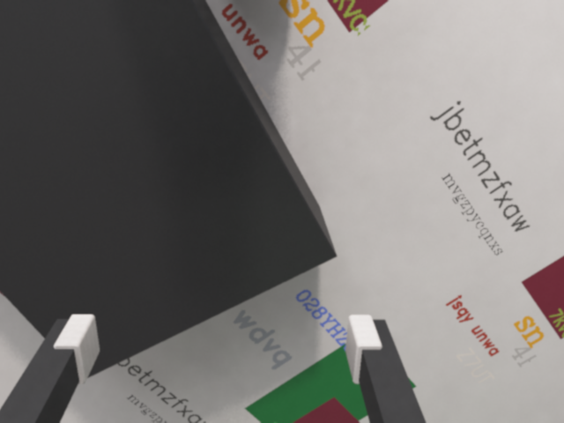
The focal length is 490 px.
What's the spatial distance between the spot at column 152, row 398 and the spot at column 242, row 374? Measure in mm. 65 mm
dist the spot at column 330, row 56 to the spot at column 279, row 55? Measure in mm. 26 mm
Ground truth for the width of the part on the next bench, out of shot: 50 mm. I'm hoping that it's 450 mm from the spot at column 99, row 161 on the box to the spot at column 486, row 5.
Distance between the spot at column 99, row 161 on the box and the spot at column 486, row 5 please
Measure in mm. 199 mm
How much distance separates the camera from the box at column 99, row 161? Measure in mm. 203 mm
